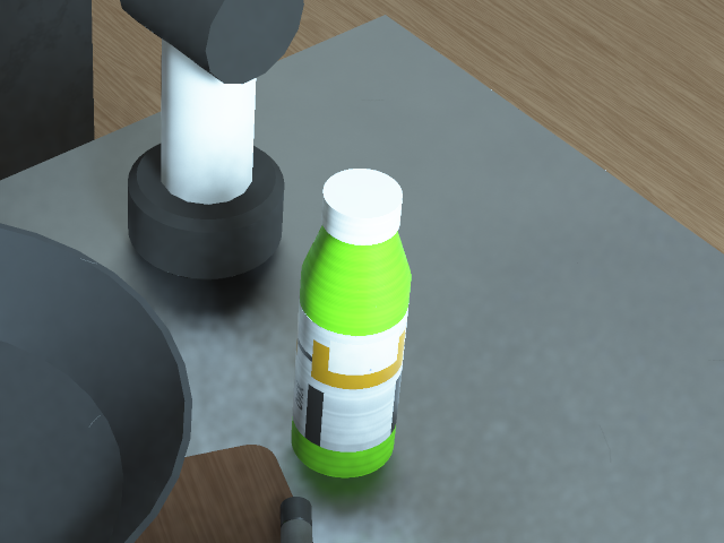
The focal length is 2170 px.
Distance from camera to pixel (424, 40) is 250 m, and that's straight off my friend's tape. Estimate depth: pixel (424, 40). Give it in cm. That 250 m doesn't fit this picture. I'd estimate 245.2 cm.
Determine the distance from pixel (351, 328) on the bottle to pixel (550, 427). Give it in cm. 12.6 cm.
